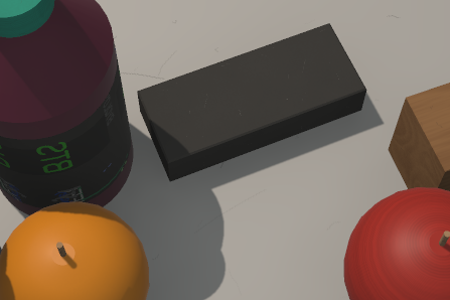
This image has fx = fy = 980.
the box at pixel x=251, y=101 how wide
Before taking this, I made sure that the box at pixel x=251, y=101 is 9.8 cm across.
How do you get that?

True size = 9.8 cm (your figure)
There's nothing to calculate: the width is 9.8 cm.
